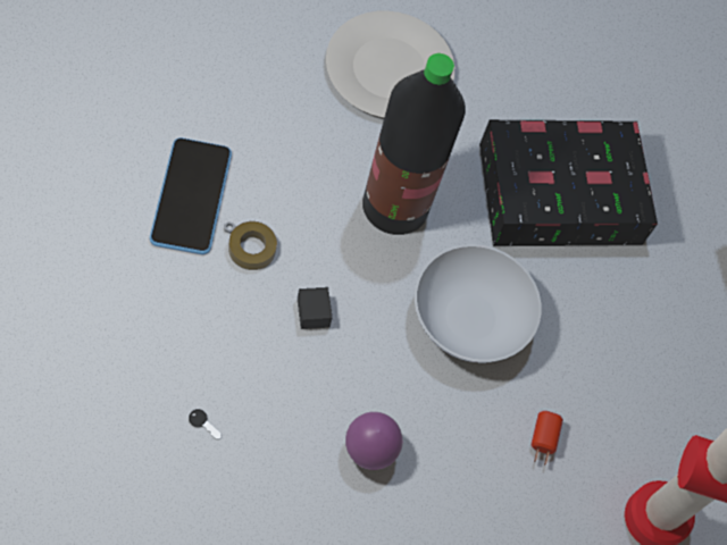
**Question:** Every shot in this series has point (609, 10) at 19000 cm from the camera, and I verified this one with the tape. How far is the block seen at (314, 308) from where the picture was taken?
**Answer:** roughly 151 cm

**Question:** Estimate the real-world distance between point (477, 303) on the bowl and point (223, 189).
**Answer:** roughly 35 cm

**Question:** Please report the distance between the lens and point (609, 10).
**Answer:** About 182 cm, going by the photo. Is 19000 cm a typo?

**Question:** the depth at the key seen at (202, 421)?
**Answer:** roughly 146 cm

